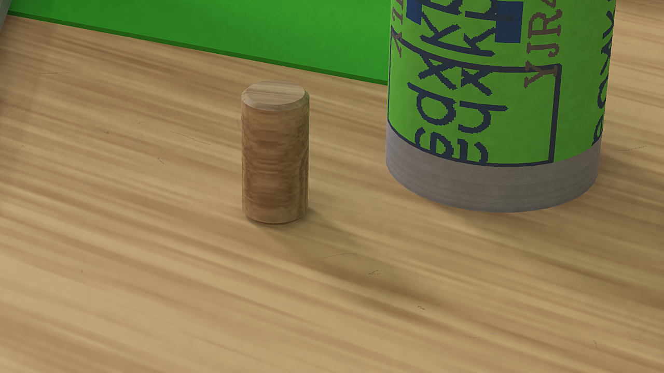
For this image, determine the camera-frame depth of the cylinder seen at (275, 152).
47.6 cm
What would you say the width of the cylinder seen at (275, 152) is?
1.9 cm
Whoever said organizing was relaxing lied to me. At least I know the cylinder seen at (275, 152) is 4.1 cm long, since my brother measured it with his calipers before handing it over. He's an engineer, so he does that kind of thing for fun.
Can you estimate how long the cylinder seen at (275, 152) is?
4.1 cm
